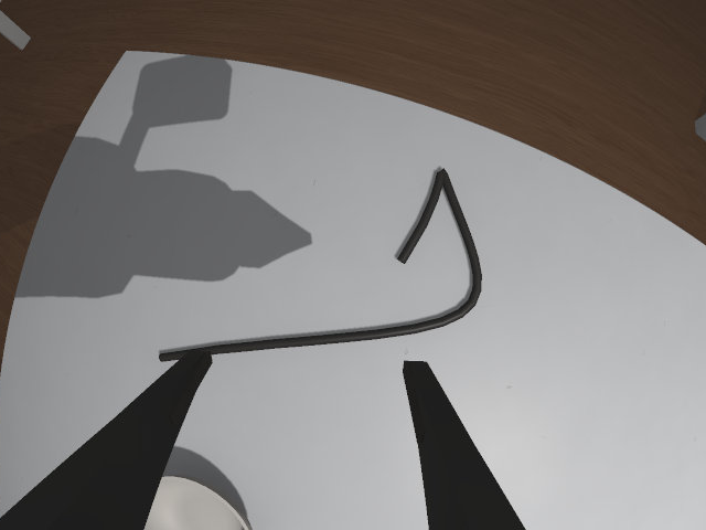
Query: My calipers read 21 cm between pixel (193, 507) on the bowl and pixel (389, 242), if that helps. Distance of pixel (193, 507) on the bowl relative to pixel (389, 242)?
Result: 21 cm
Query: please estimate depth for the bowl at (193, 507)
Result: 17.8 cm
